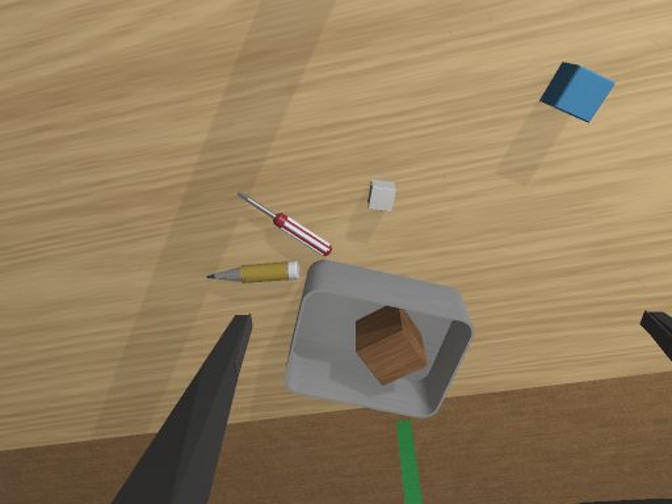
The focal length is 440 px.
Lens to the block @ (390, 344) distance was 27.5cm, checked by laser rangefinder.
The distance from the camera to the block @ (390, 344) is 27.5cm.
